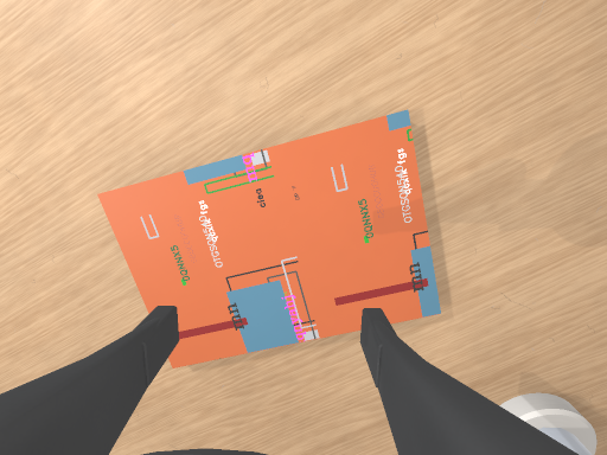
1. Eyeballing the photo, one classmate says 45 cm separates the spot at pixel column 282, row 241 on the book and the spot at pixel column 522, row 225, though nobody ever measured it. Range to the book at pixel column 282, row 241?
Approximately 22.6 cm.
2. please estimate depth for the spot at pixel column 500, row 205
Approximately 22.9 cm.
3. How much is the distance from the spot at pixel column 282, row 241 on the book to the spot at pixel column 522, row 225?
Approximately 18.9 cm.
